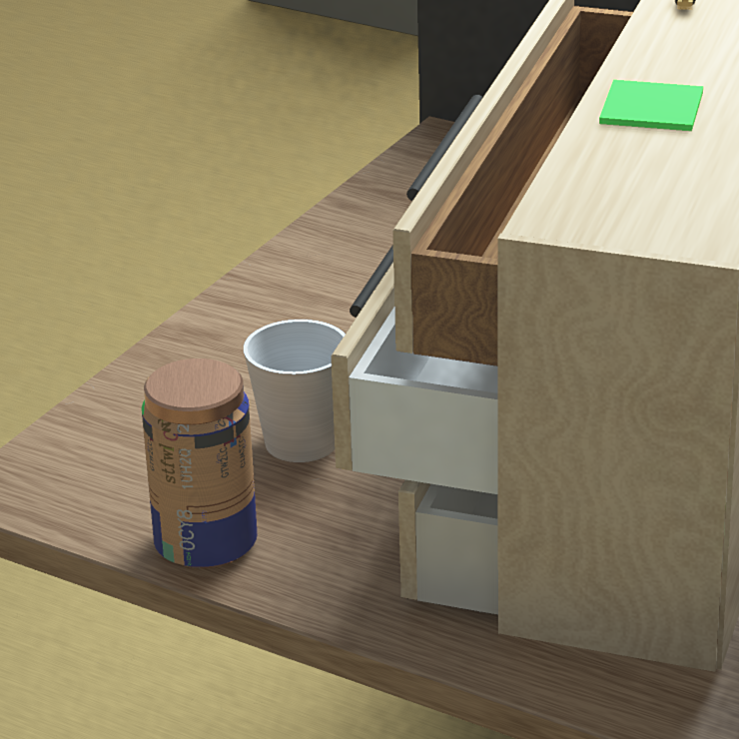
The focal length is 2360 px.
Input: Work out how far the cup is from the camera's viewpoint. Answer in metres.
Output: 1.85 m
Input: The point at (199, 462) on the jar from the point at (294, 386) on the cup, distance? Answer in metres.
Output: 0.15 m
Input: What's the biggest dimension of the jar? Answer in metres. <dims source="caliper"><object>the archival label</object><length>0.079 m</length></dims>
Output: 0.16 m
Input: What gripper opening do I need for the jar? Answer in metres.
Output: 0.08 m
